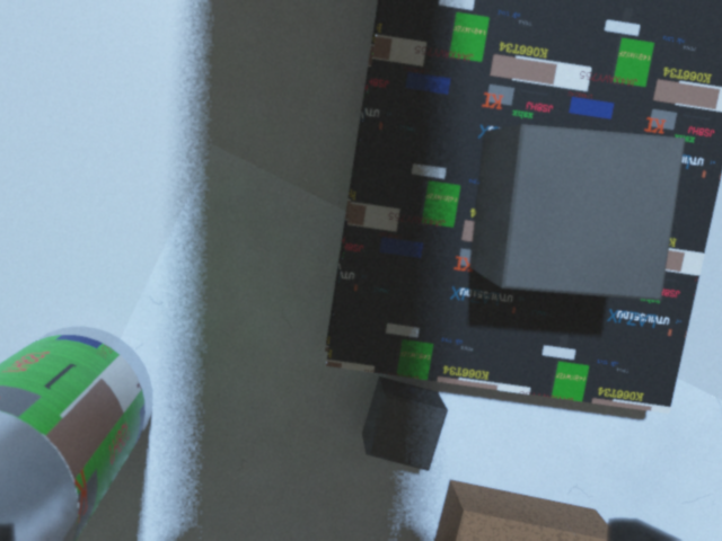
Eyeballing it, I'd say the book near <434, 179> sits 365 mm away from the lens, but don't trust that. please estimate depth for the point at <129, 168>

around 294 mm

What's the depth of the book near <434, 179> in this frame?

around 279 mm

